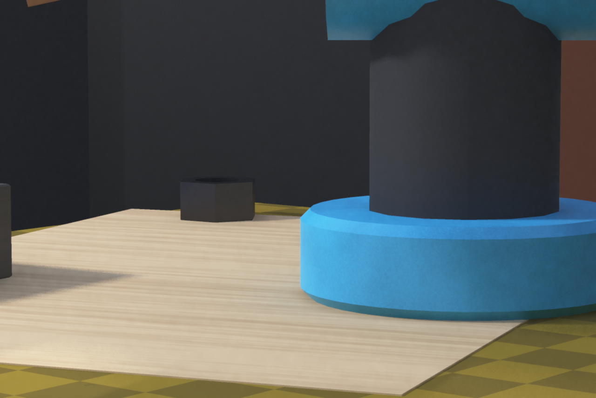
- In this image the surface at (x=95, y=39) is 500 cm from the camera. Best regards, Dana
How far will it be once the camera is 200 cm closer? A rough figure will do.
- 300 cm
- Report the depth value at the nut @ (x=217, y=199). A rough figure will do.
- 121 cm
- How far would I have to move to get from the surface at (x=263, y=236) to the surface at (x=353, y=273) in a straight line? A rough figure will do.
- 28 cm
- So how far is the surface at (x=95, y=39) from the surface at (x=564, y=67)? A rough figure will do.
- 353 cm
